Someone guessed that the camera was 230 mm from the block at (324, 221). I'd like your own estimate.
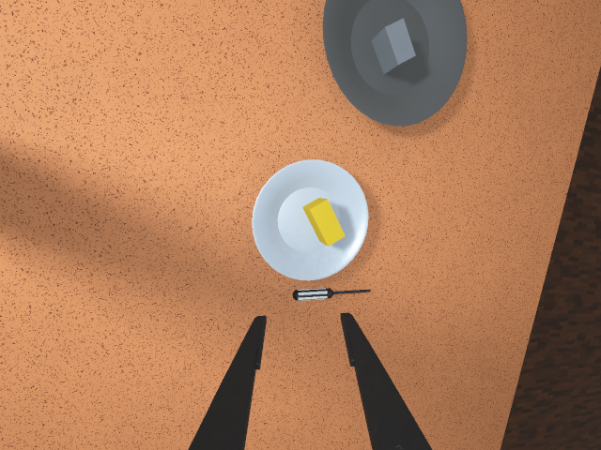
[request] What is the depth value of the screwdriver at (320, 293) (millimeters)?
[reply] 341 mm
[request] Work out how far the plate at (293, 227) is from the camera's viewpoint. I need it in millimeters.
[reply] 326 mm
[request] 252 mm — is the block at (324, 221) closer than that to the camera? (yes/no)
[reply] no
